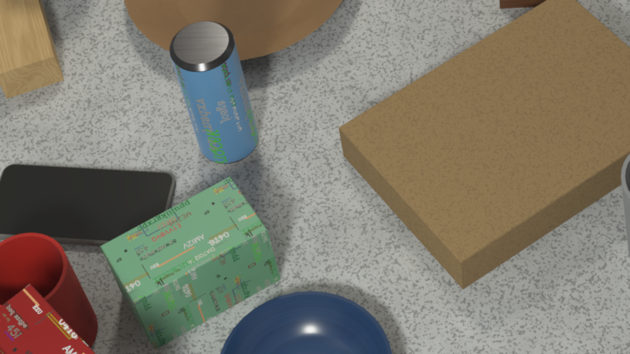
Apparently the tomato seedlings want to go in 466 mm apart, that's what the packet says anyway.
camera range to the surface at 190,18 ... 1326 mm
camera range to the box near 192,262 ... 1082 mm
